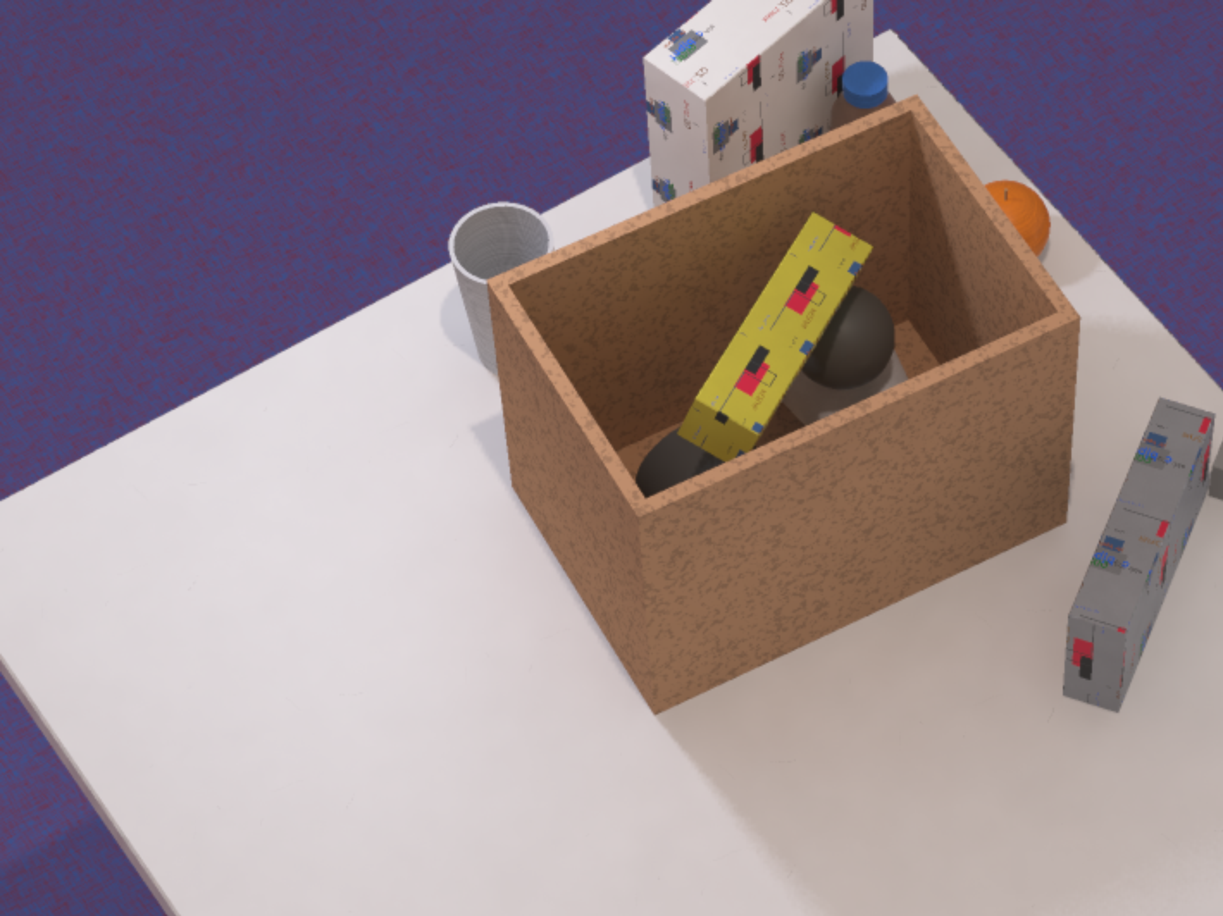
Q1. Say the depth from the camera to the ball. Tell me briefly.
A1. About 2.65 meters from the camera.

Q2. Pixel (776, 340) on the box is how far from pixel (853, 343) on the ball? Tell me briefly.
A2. Roughly 0.1 meters in a straight line.

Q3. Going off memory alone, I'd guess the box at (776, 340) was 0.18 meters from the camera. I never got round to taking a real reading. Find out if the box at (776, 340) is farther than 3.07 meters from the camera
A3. no

